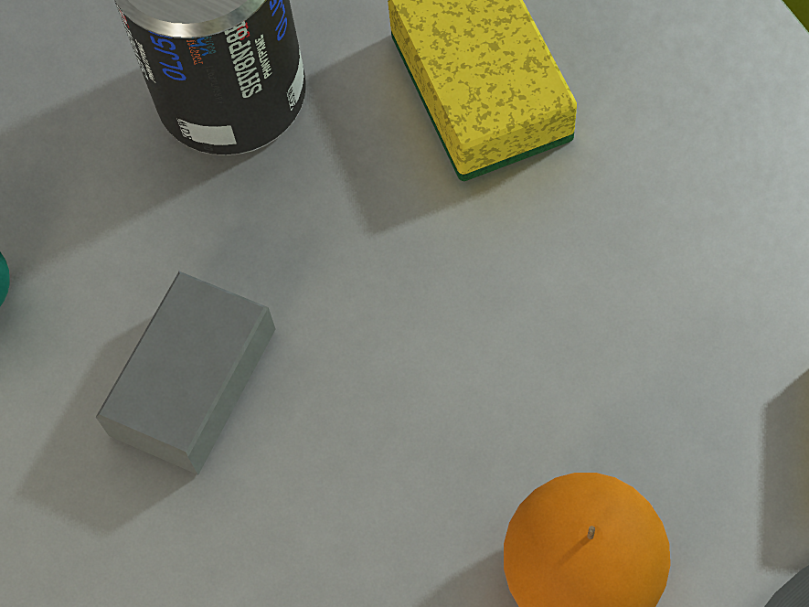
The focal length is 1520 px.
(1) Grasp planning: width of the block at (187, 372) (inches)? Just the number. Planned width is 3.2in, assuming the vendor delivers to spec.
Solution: 2
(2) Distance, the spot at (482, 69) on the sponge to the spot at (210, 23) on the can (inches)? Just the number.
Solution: 5.4
